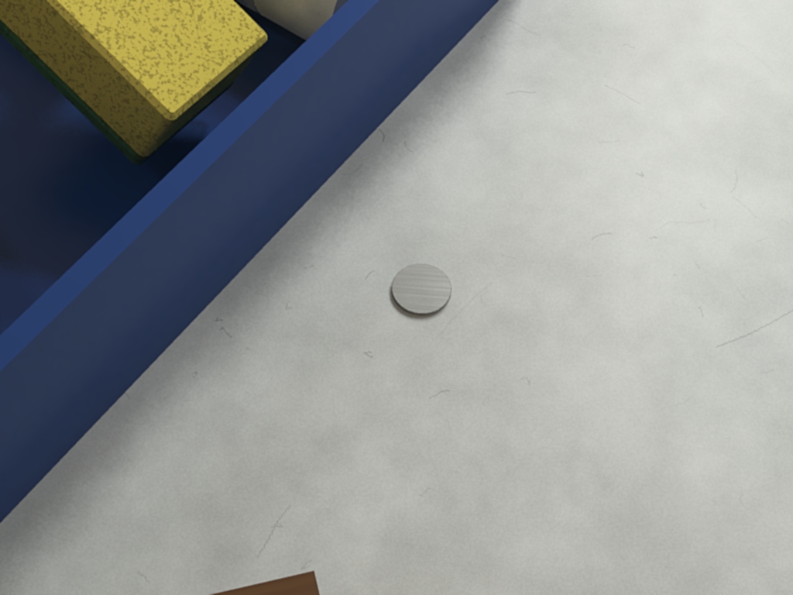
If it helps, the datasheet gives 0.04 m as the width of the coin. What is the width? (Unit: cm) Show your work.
Real size = 4.0 cm (as stated)
No estimate is needed, so the answer is 4.0 cm.
